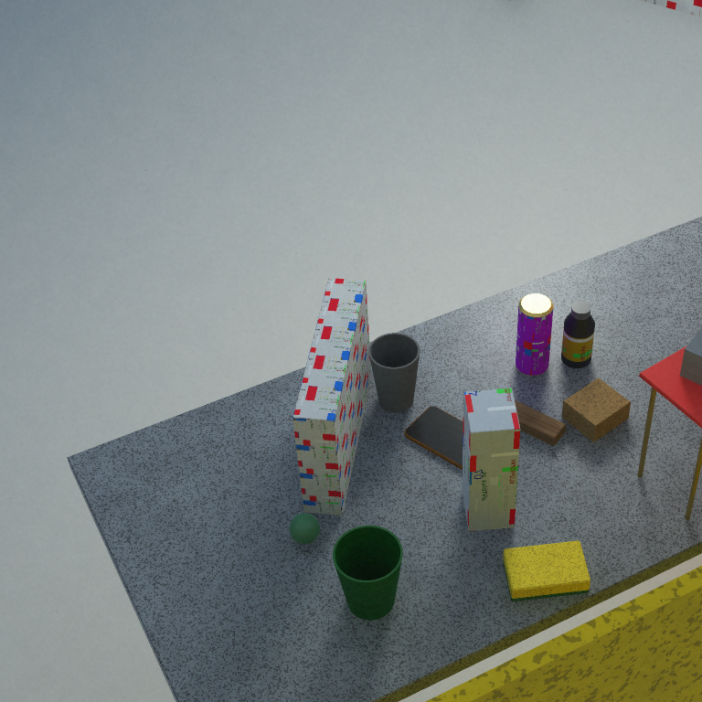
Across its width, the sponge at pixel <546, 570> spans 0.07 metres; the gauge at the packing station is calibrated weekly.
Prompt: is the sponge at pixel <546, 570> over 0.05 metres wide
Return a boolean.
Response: true

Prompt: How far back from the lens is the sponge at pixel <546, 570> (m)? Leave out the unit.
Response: 1.66

